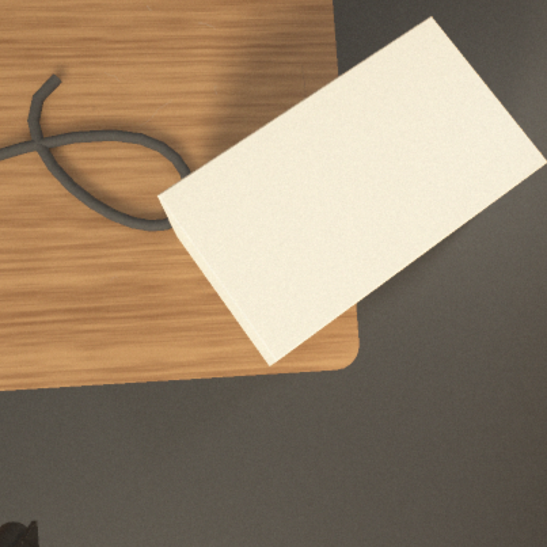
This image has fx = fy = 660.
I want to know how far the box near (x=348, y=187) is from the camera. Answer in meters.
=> 0.29 m
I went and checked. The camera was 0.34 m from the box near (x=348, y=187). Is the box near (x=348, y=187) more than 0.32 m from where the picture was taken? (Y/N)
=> Y
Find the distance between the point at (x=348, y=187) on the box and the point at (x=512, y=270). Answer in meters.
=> 0.16 m
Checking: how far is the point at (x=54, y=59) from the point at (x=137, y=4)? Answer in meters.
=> 0.07 m
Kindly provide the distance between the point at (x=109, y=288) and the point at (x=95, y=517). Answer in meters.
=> 0.14 m
